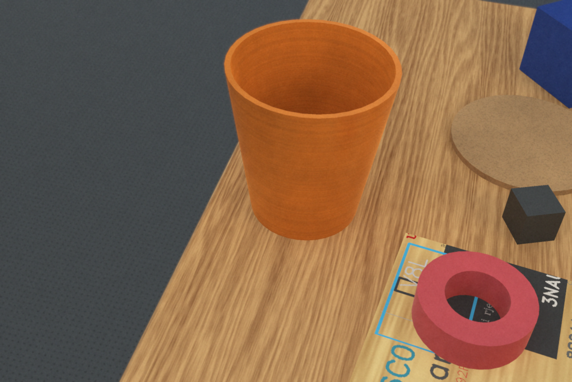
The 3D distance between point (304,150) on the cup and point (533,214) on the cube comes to 5.4 inches.
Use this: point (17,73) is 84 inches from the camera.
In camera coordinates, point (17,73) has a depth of 84 inches.
